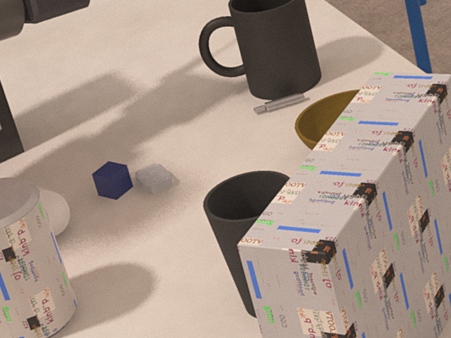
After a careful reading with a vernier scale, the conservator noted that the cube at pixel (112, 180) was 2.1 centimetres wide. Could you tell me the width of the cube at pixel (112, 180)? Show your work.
Physical size ~ 2.1 cm (given)
Answer: 2.1 cm
